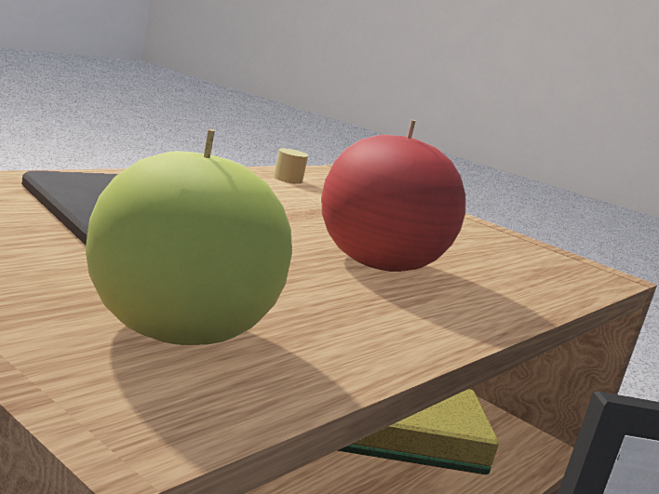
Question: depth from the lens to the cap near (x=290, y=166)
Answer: 23 inches

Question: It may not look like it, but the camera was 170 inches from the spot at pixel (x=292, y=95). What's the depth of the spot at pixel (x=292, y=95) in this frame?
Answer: 170 inches

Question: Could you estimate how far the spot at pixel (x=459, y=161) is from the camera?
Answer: 145.7 inches

